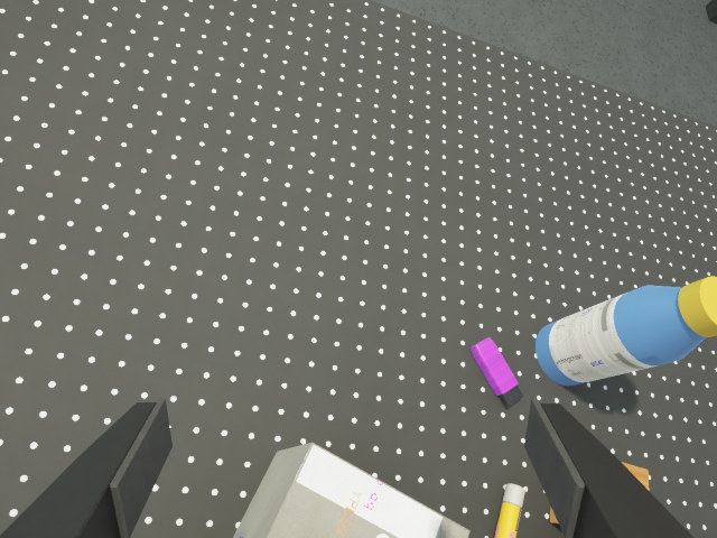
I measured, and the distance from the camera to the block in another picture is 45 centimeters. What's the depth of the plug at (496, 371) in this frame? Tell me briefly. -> The distance between the lens and the plug at (496, 371) is 34.8 centimeters.
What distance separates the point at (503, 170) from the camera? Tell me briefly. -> The camera is separated from the point at (503, 170) by 42.9 centimeters.
